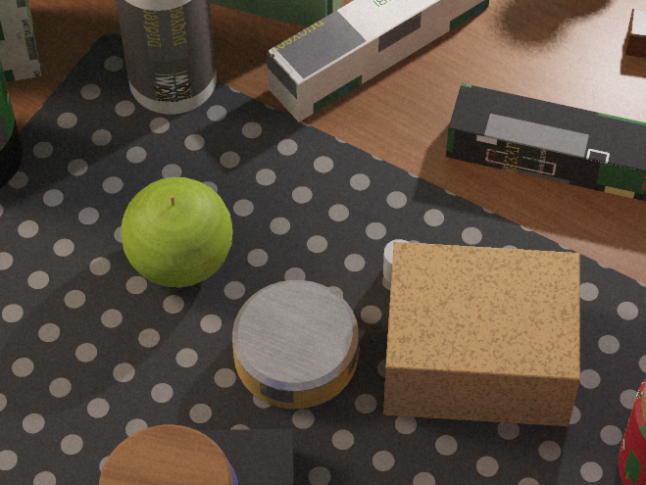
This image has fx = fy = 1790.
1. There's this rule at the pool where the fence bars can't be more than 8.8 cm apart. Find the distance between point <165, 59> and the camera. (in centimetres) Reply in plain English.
Estimated at 128.7 cm.
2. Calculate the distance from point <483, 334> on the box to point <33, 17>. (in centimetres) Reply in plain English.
46.6 cm
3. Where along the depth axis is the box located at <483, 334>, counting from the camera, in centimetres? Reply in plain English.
Its depth is about 116.5 cm.
